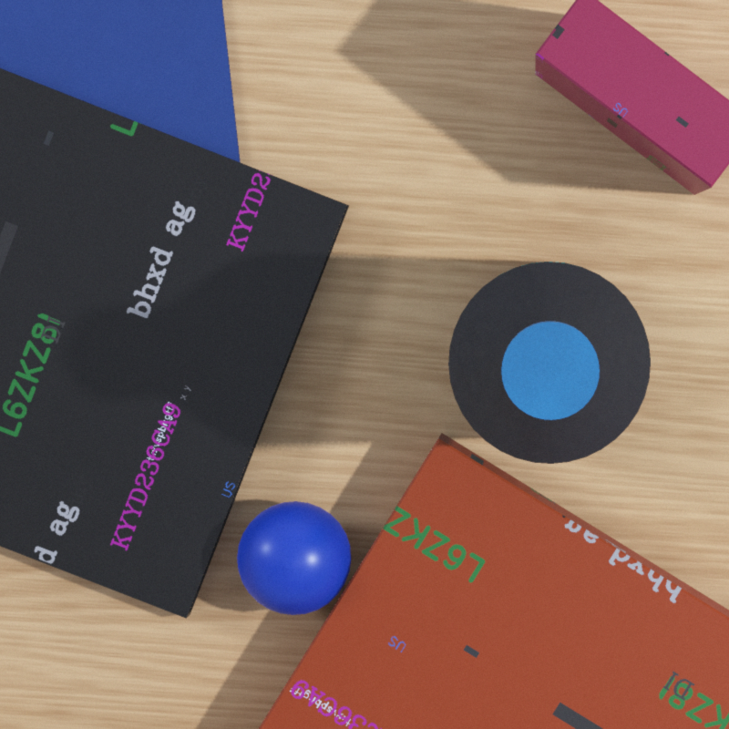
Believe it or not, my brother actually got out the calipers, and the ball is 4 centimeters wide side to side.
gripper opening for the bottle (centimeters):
6
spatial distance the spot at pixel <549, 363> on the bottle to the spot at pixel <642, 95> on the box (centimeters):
13
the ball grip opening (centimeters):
4
